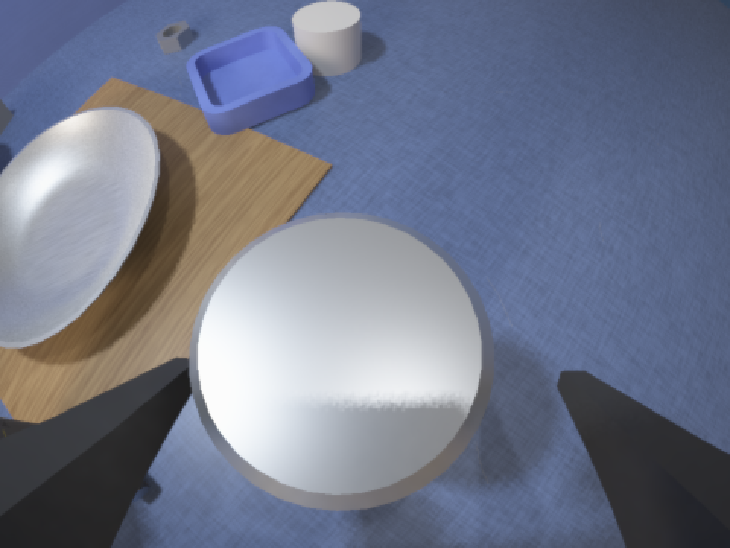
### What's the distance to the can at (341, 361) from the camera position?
Depth: 7.5 cm.

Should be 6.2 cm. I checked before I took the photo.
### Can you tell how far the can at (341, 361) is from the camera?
6.2 cm.

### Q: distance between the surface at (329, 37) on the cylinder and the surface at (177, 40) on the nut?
It comes to 13.6 cm.

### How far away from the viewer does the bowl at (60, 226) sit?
18.5 cm from the camera.

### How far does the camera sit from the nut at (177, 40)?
Depth: 24.5 cm.

